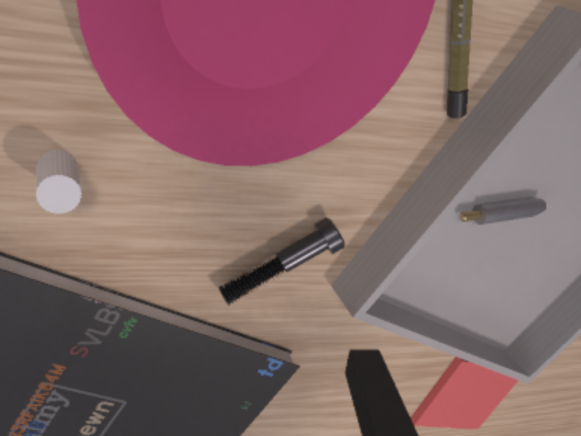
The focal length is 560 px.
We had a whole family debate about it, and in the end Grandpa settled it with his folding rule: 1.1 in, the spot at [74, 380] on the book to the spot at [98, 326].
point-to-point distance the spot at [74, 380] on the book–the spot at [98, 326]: 1.1 in
